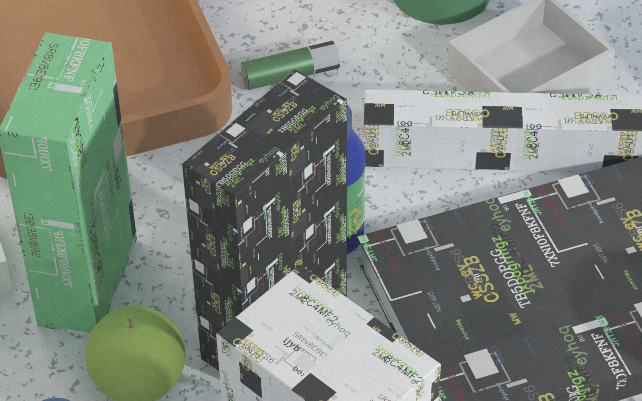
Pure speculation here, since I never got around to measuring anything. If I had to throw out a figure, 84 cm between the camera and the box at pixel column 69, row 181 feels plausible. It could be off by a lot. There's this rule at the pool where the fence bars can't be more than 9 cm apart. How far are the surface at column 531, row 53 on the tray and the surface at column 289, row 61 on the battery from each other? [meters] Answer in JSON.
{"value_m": 0.181}
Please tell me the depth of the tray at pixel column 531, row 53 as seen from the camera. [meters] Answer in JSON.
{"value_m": 1.334}
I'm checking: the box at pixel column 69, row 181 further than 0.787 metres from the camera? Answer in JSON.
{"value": true}
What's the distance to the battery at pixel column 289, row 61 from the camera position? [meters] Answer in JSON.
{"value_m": 1.307}
